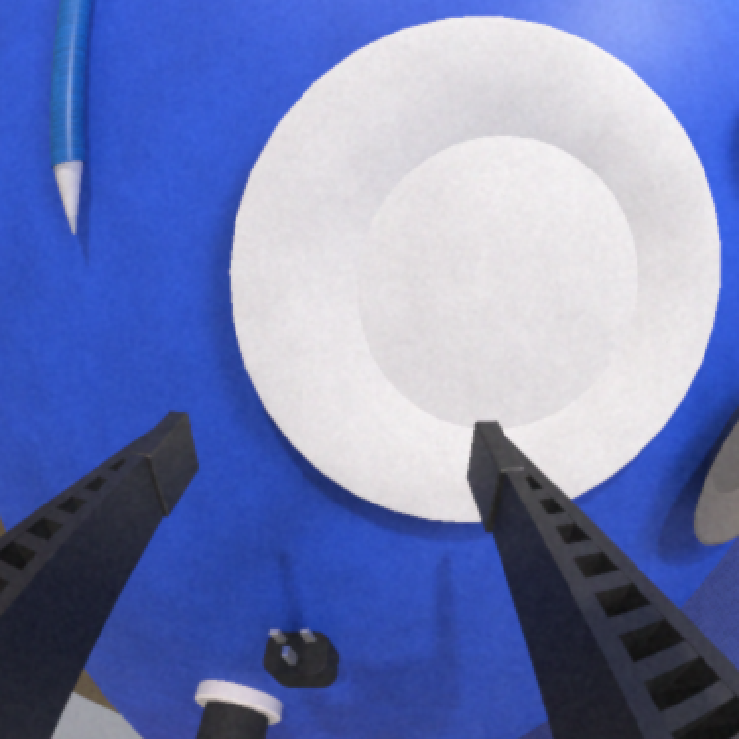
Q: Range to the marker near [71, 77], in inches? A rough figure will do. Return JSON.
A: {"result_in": 4}
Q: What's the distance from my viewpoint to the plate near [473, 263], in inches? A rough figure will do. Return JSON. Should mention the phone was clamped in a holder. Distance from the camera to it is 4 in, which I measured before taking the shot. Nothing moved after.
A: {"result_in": 4}
